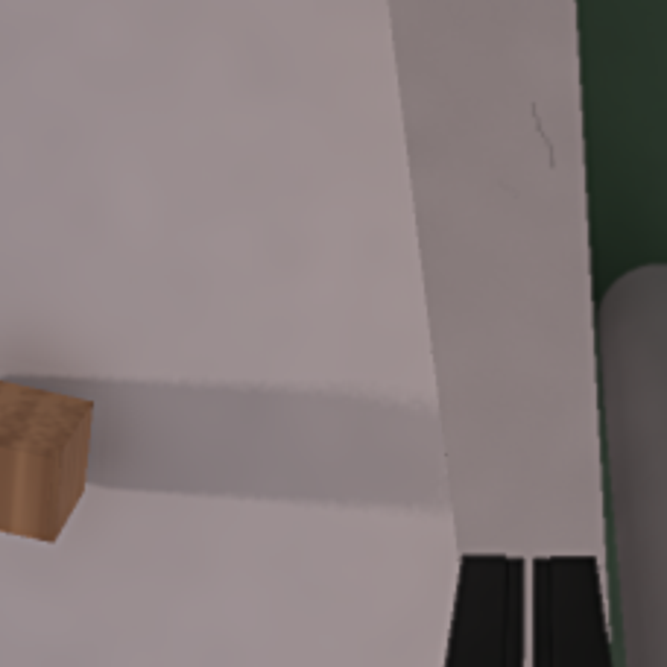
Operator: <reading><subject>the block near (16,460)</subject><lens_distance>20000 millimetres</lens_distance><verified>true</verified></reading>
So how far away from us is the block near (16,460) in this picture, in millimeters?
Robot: That 20000 millimetres doesn't fit this picture. I'd estimate 274 millimetres.
